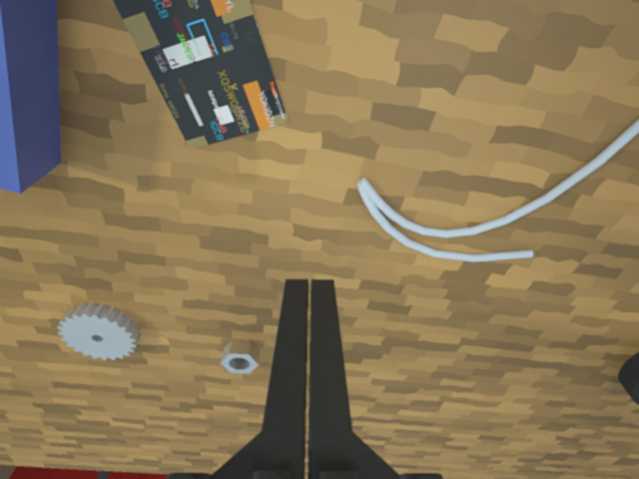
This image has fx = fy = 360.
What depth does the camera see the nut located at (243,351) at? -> 27.3 centimeters
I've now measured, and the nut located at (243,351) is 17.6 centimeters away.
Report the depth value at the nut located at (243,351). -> 17.6 centimeters
